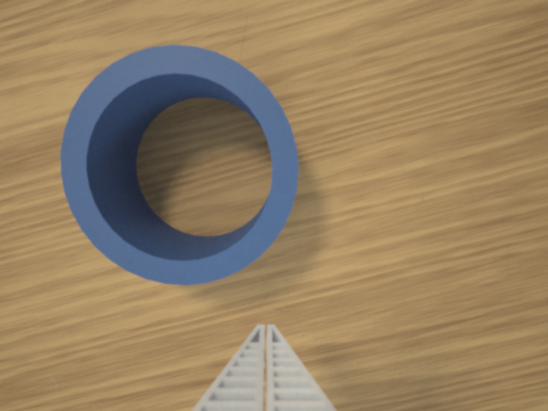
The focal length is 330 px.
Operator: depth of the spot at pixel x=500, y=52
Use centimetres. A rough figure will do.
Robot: 17
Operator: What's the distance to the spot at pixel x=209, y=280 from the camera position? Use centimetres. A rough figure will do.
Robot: 14
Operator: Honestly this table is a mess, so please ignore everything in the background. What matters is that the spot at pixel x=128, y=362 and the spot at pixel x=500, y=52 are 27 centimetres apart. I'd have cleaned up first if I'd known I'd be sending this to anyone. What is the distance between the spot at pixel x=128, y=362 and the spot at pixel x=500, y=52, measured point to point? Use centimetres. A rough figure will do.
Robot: 27
